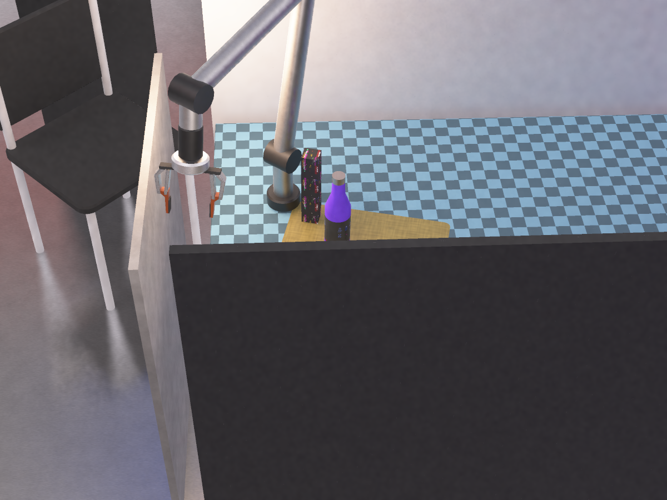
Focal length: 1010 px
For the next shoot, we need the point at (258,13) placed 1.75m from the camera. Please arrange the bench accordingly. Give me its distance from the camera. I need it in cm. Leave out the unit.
208
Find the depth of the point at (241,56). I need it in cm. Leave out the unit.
205
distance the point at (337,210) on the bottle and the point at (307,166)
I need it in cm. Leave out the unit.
14
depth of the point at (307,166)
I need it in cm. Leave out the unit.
233
